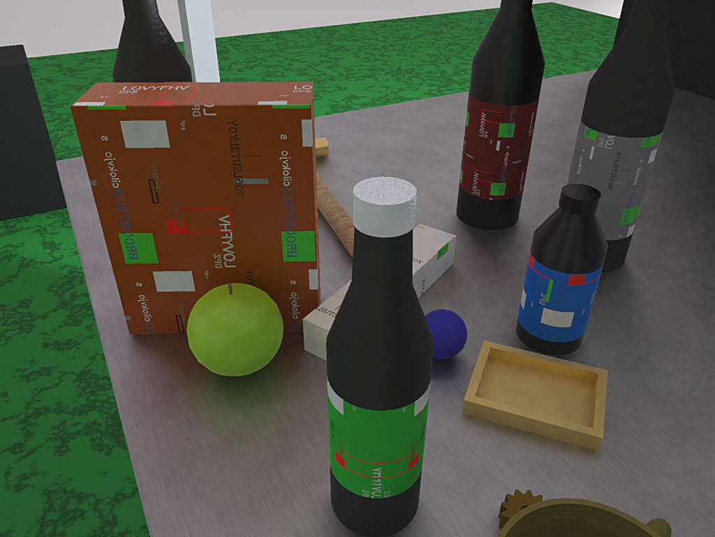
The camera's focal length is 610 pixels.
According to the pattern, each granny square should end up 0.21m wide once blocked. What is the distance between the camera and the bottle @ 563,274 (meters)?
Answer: 0.491
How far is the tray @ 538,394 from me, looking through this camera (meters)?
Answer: 0.492
